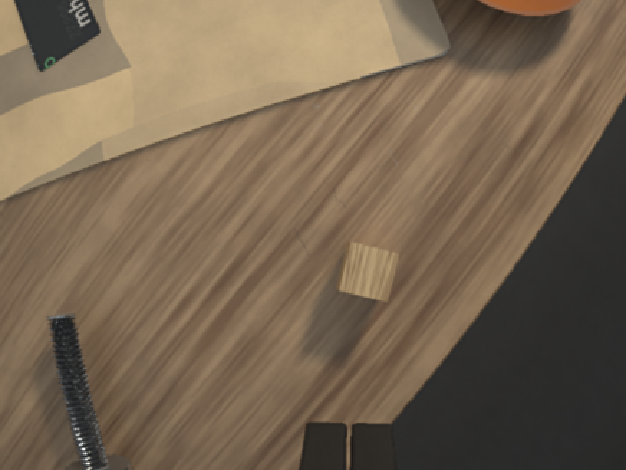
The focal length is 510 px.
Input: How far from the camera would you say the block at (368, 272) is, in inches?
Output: I'd say 11 inches.
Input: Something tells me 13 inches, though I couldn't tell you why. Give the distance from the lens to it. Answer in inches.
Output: Close to 11 inches.
